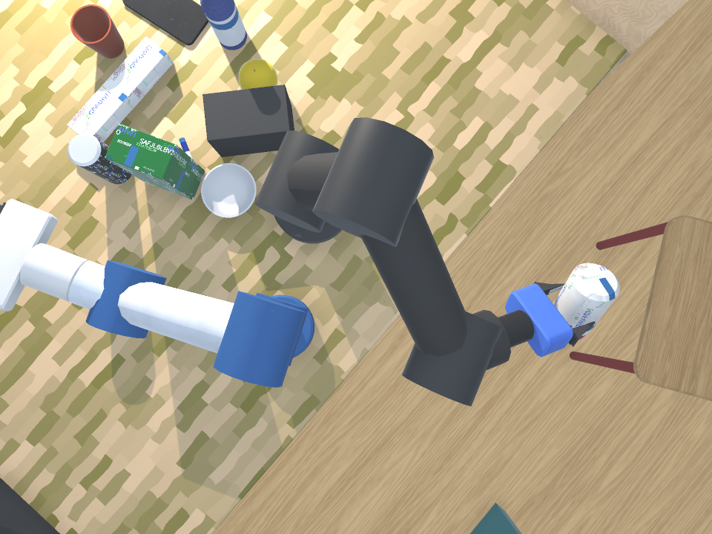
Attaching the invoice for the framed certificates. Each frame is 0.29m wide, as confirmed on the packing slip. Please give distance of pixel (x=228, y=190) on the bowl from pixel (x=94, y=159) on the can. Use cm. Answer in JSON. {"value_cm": 22.4}
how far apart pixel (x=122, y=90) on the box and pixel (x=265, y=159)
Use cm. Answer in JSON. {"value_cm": 27.6}
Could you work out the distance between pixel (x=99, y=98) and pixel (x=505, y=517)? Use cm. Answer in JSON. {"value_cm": 155.3}
